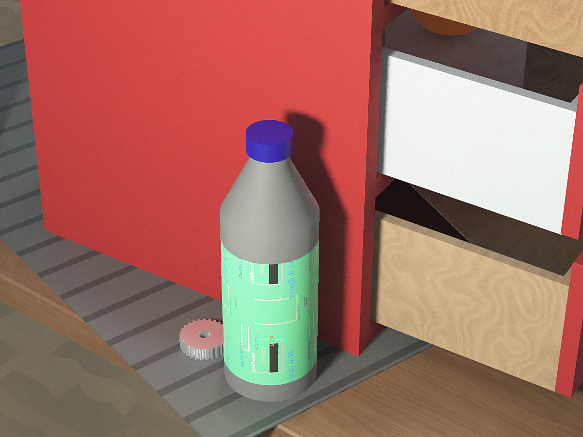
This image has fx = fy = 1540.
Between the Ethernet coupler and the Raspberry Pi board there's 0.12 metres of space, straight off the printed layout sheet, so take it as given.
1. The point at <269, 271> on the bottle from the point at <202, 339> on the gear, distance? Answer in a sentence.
The 3D distance between the point at <269, 271> on the bottle and the point at <202, 339> on the gear comes to 0.126 metres.
